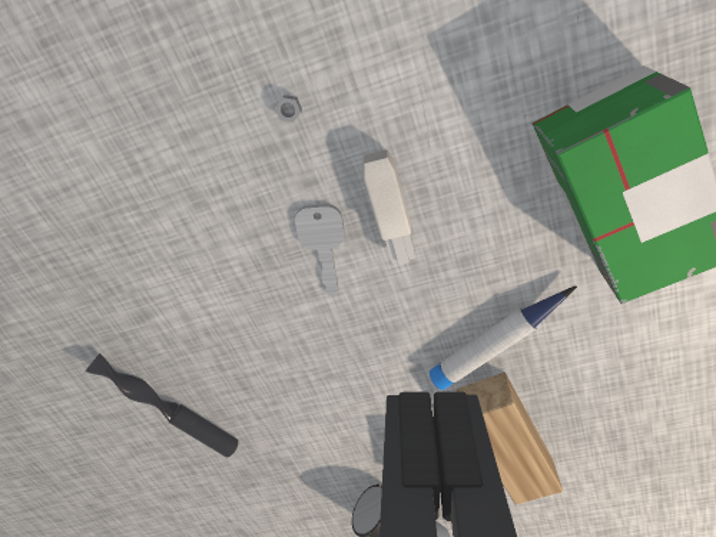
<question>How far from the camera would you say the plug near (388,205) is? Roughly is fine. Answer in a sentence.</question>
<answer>The z-distance from the camera to the plug near (388,205) is 23 cm.</answer>
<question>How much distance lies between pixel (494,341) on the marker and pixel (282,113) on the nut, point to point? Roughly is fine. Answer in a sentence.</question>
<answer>Going straight from pixel (494,341) on the marker to pixel (282,113) on the nut covers 15 cm.</answer>
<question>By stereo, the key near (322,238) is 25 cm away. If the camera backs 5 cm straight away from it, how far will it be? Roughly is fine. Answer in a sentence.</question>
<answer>Going by the figure you gave, it's 30 cm.</answer>
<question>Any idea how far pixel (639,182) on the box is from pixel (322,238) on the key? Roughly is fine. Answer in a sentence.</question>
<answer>The straight-line distance between pixel (639,182) on the box and pixel (322,238) on the key is 14 cm.</answer>
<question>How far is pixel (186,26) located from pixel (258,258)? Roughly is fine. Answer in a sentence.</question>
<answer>Taking depth into account, pixel (186,26) and pixel (258,258) are 11 cm apart.</answer>
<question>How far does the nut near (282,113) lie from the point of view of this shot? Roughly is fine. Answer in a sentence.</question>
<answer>The z-distance from the camera to the nut near (282,113) is 22 cm.</answer>
